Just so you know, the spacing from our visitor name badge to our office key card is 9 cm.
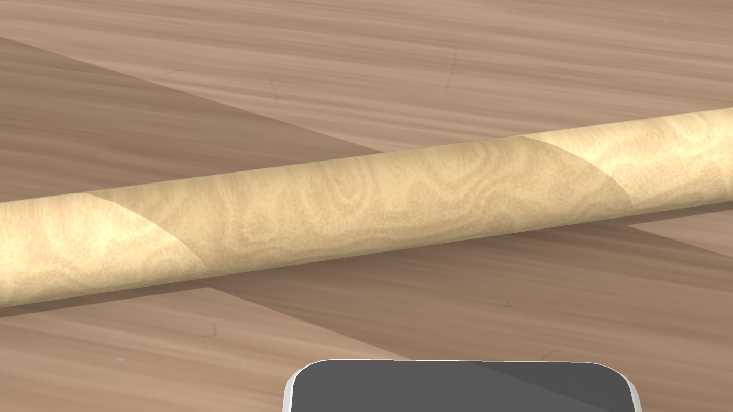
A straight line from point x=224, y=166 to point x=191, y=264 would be 6 cm long.
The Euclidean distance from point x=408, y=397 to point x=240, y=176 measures 7 cm.
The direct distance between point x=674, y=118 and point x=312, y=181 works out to 10 cm.
